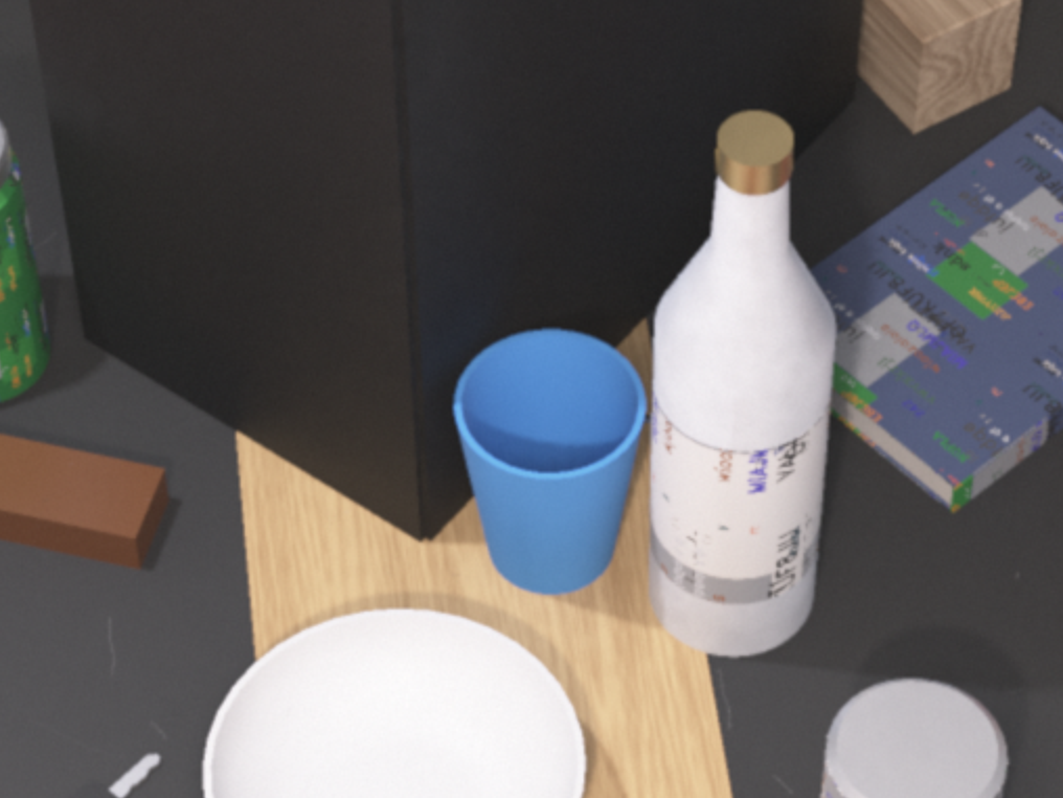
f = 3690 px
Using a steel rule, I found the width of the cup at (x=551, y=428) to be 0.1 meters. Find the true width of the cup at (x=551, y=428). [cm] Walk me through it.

Real size = 10.0 cm (as stated)
There's nothing to calculate: the width is 10.0 cm.
